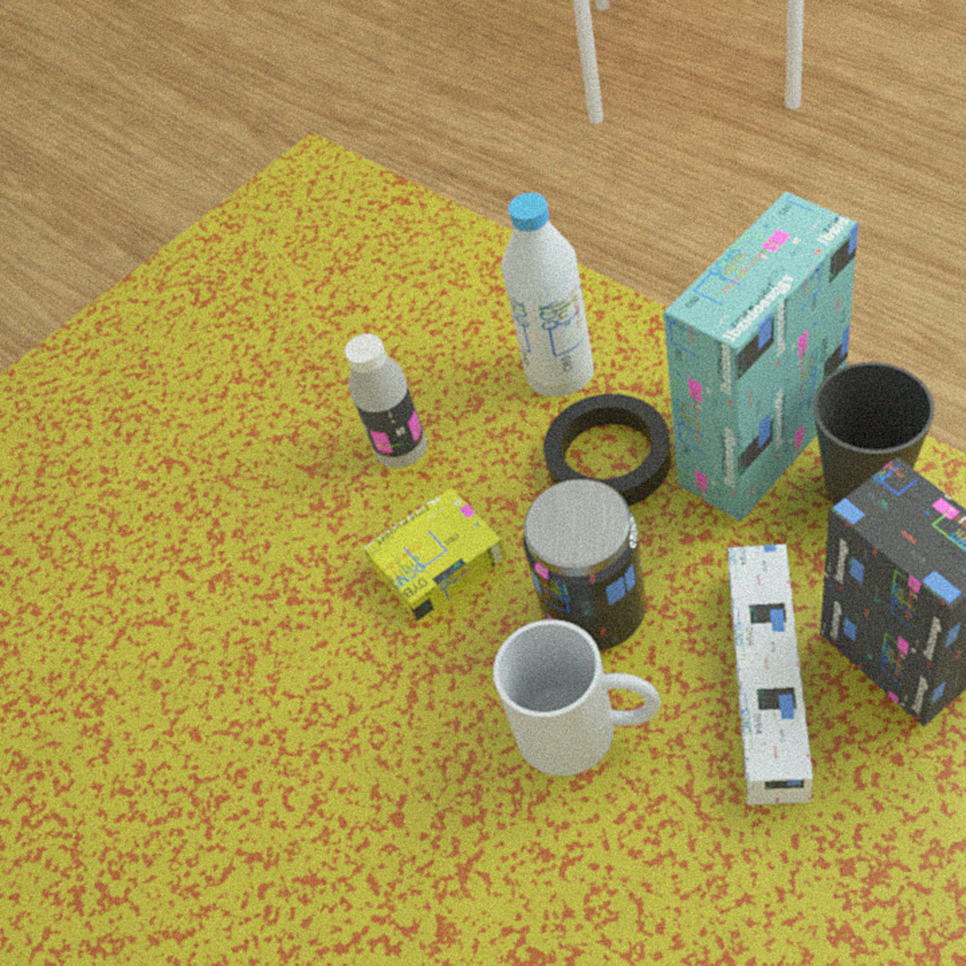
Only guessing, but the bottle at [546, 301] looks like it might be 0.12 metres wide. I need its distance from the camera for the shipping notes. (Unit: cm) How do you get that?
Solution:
Physical span ≈ 6.0 cm
Endpoints: (508, 301), (580, 287)
Span in pixels = √((580 - 508)² + (301 - 287)²) = 73 px
Focal length ≈ 1250 px
Depth = focal length · physical span / span in pixels = 1250 · 6.0 / 73 = 102.7 cm
